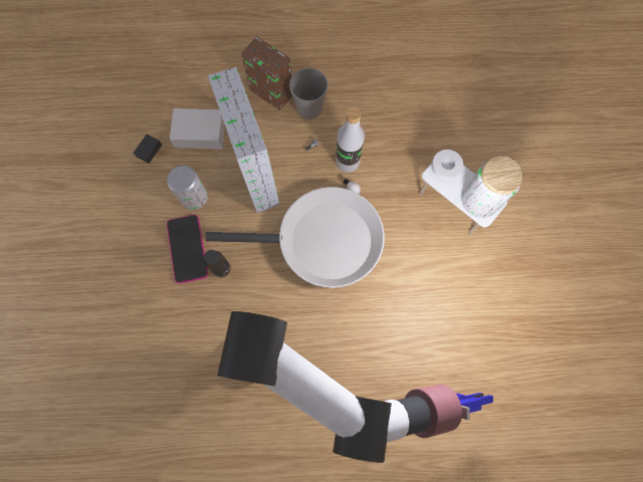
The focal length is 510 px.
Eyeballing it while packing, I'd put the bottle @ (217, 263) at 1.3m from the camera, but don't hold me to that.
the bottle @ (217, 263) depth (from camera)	1.088m
